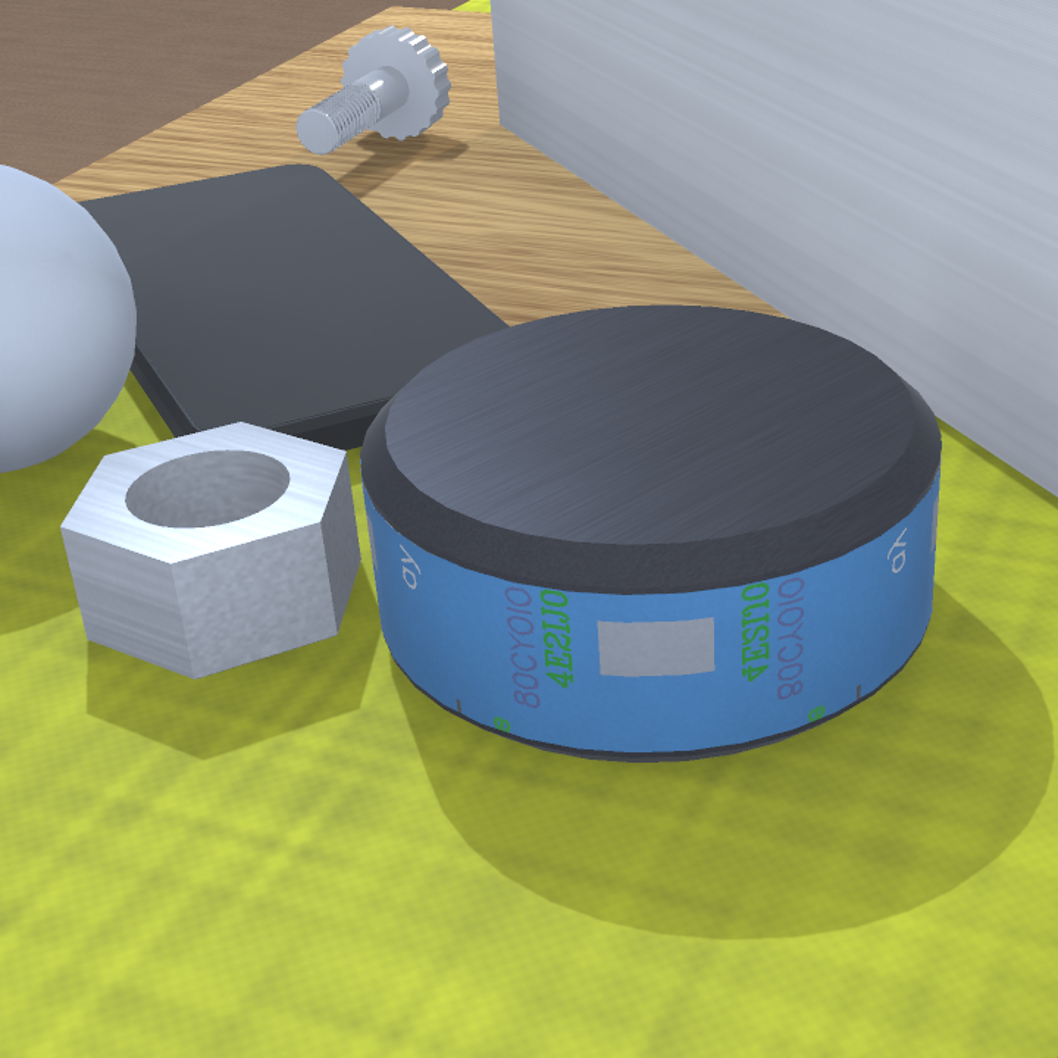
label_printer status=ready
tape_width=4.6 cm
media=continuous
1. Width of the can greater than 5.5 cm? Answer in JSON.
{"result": true}
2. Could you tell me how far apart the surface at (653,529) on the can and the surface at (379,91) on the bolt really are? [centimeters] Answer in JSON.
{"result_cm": 26.4}
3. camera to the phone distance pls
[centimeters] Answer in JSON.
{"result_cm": 35}
